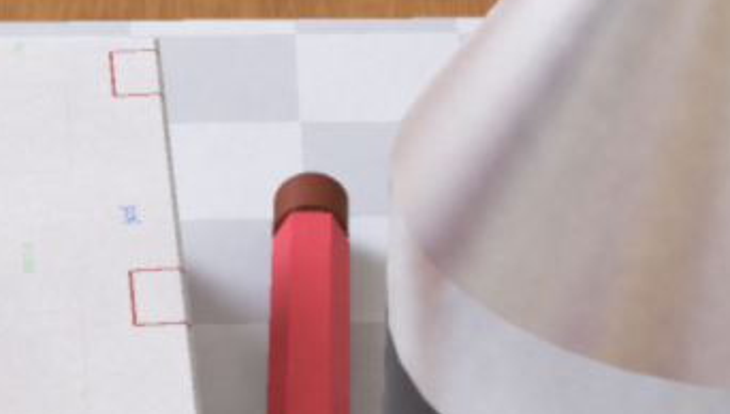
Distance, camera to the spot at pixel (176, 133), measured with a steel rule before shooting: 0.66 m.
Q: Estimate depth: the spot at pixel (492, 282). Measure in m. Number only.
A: 0.365
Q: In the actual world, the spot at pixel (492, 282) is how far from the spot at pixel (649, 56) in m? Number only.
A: 0.032
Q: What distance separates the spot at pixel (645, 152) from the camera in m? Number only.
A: 0.356
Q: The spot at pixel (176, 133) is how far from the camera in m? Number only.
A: 0.66
